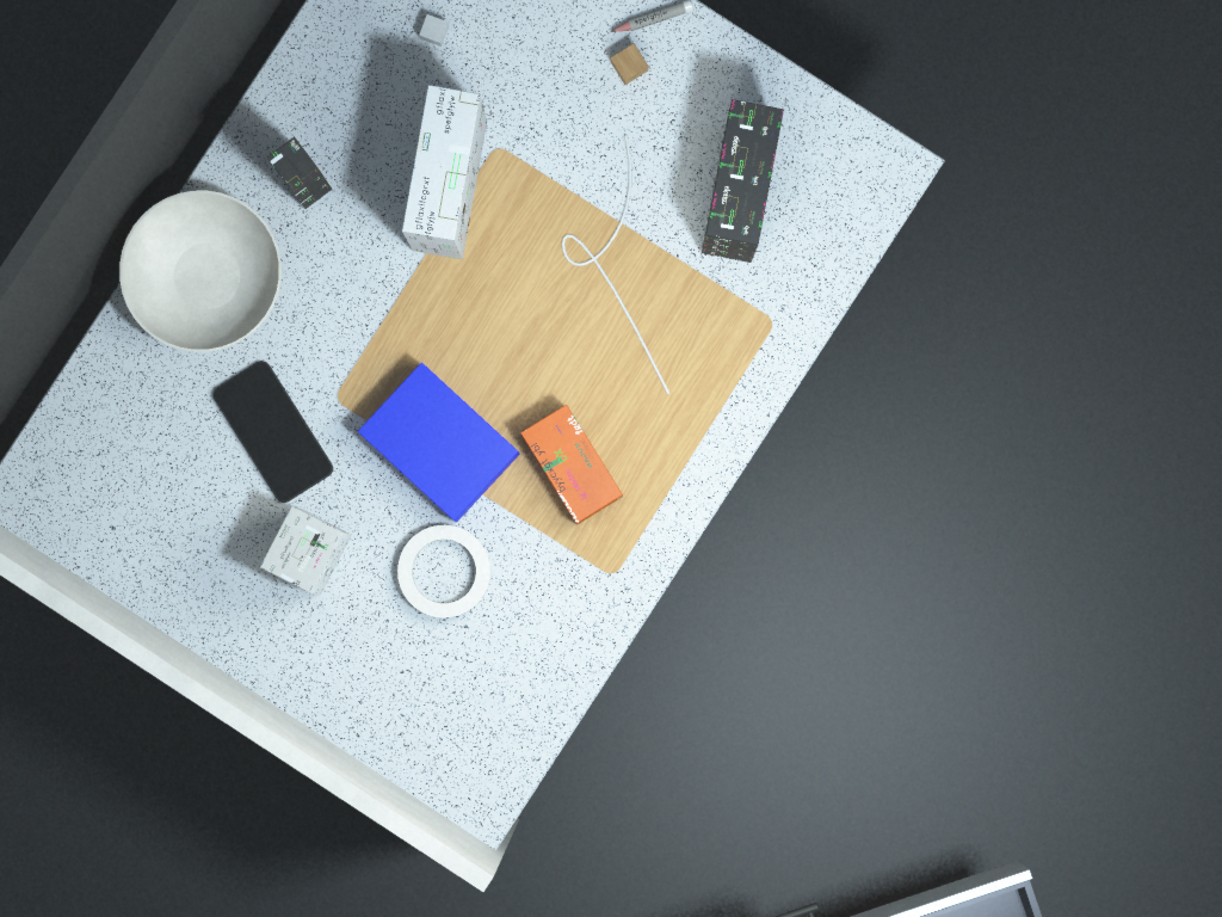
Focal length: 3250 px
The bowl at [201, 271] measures 0.19 m across.
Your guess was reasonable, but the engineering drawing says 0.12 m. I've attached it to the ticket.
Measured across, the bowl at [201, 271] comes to 0.12 m.
